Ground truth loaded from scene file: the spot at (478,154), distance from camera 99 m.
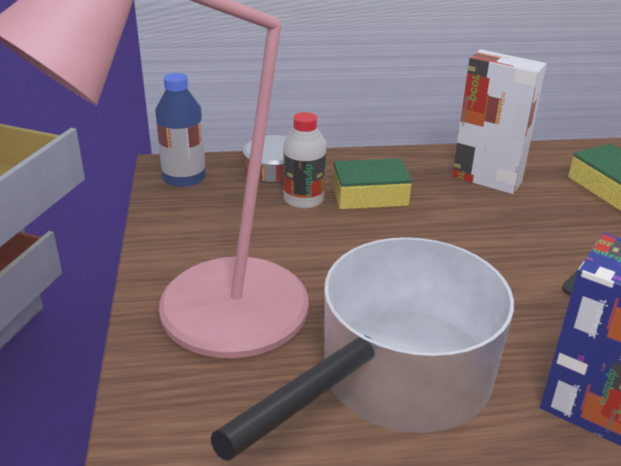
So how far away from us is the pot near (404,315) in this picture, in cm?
77 centimetres
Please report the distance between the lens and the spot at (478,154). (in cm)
I think there's been a mix-up: it looks like 99.1 centimetres, not 99 m.
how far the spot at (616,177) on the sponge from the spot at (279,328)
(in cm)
51.8 centimetres
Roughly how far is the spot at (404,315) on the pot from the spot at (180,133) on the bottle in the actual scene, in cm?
38.8 centimetres
